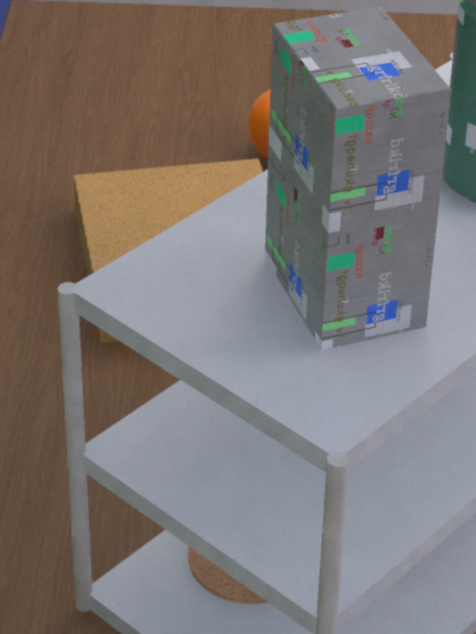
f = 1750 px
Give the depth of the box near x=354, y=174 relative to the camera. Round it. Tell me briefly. The distance between the lens and the box near x=354, y=174 is 95 centimeters.
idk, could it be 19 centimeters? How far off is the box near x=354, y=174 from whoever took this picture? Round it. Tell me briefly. The z-distance from the camera to the box near x=354, y=174 is 95 centimeters.
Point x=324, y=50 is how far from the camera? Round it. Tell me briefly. The camera sees point x=324, y=50 at a depth of 96 centimeters.
